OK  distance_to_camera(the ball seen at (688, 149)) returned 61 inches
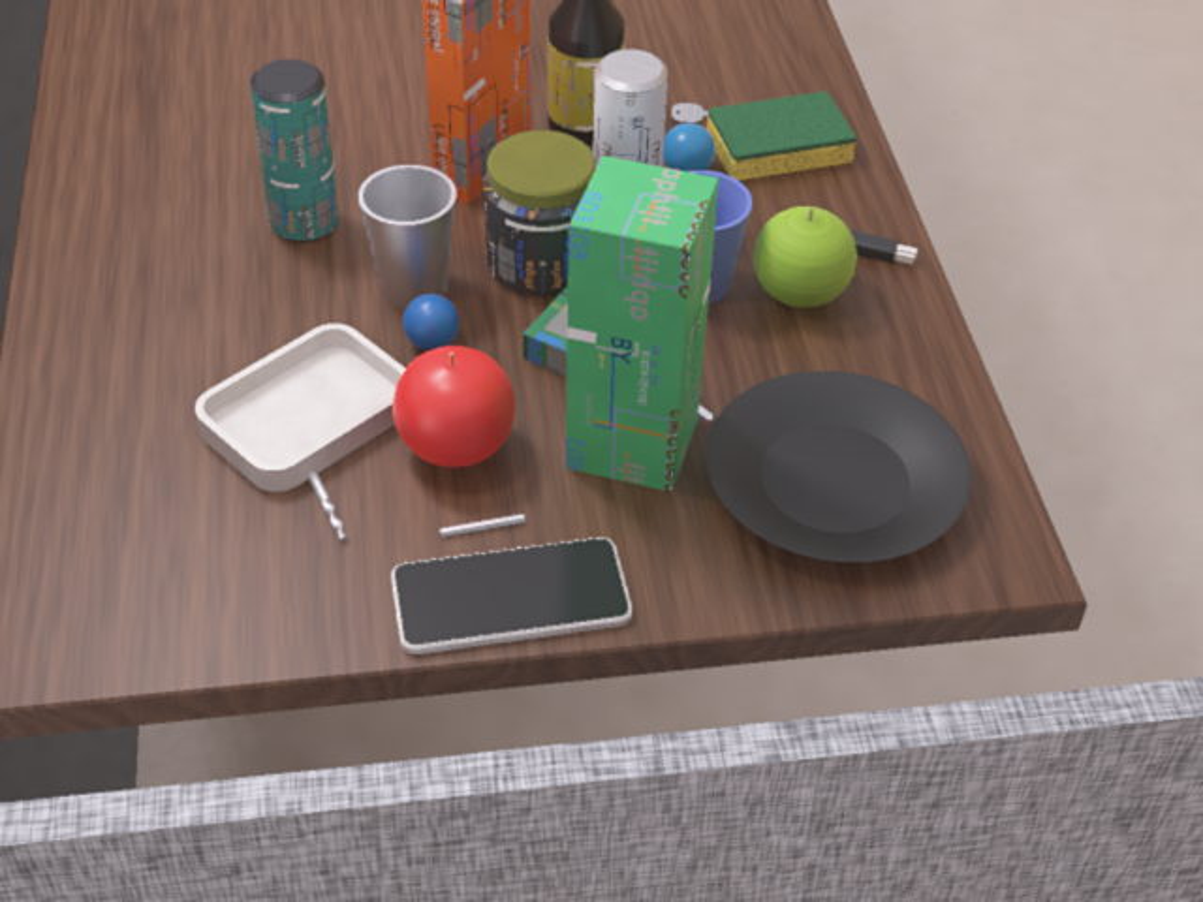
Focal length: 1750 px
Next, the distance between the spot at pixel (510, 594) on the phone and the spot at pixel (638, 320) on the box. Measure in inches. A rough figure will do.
8 inches

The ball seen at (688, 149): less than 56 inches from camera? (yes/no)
no

